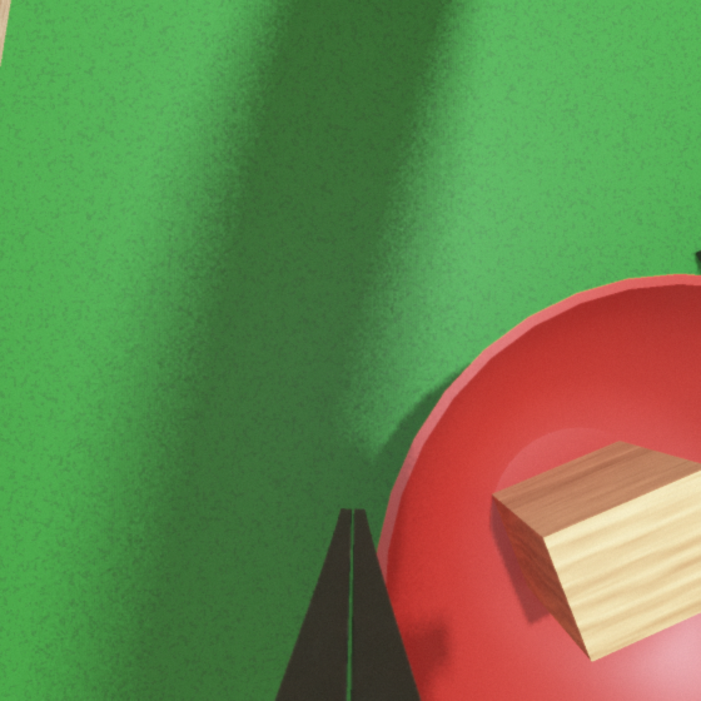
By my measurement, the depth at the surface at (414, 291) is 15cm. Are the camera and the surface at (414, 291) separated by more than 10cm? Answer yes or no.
Yes
